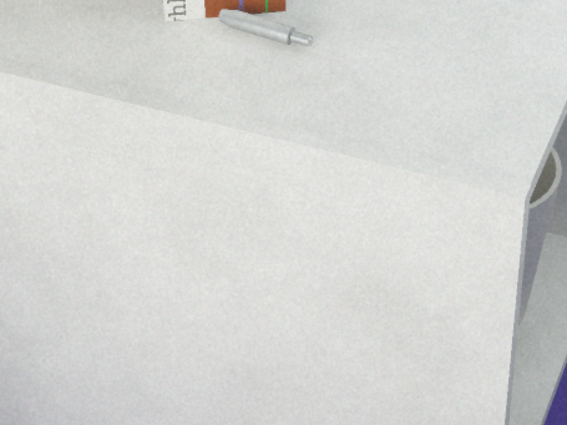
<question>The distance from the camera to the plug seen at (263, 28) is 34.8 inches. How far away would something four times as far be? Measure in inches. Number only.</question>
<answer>139.2</answer>
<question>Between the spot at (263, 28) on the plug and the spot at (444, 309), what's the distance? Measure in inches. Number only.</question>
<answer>6.3</answer>
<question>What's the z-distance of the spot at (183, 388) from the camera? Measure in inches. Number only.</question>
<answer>38.5</answer>
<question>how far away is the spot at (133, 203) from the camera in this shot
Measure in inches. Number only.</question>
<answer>35.4</answer>
